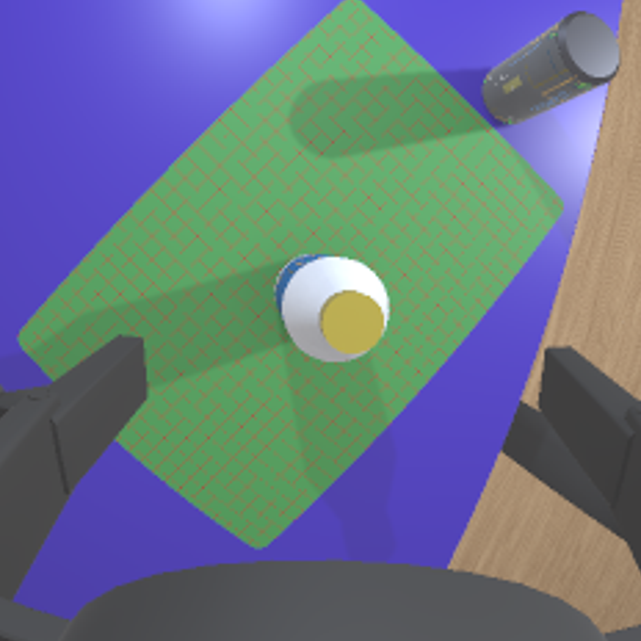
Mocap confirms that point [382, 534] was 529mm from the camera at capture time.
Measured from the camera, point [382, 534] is 529mm away.
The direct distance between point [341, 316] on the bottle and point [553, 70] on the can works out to 251mm.
